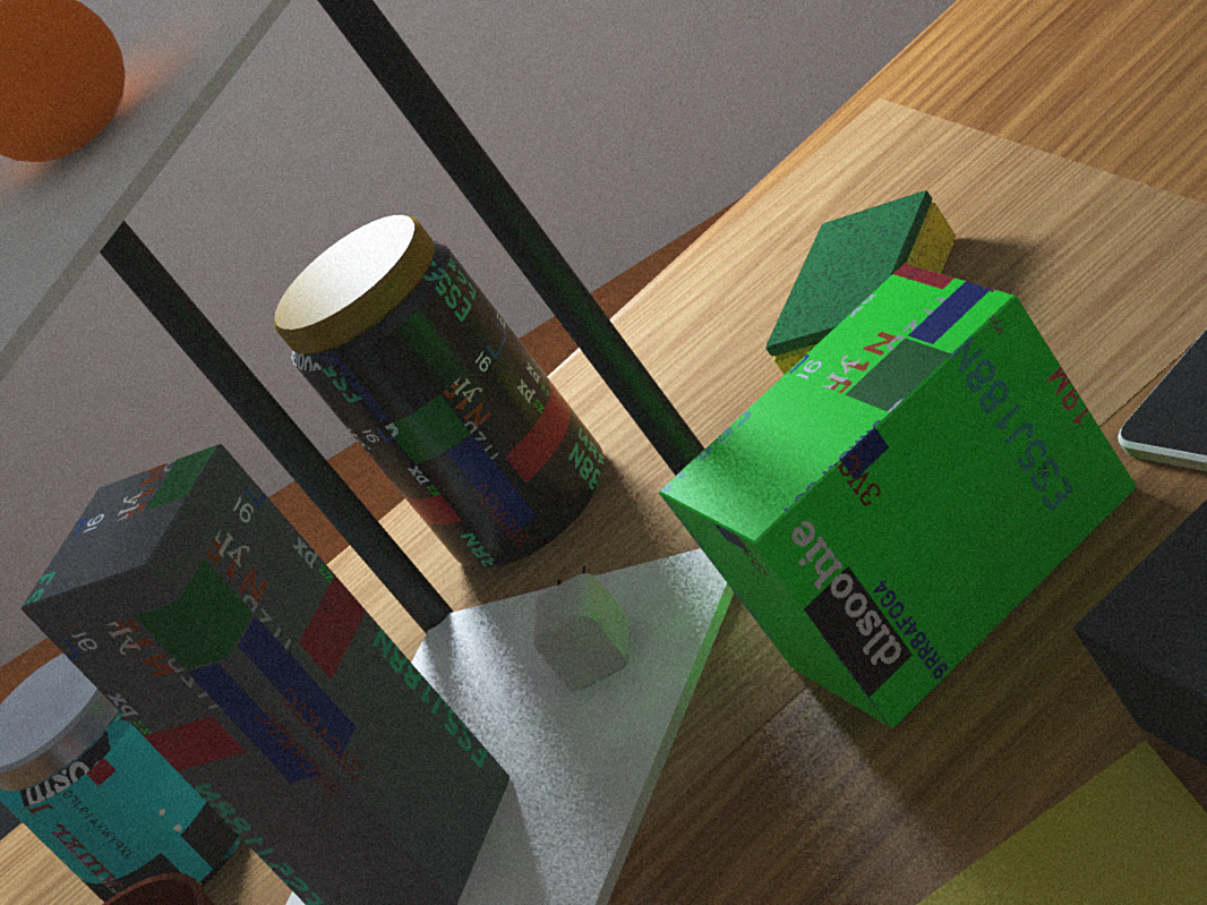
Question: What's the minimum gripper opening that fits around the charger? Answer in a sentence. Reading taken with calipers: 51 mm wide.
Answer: The charger measures 51 mm across.

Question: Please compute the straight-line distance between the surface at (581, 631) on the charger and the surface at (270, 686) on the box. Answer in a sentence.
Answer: The 3D distance between the surface at (581, 631) on the charger and the surface at (270, 686) on the box comes to 203 mm.

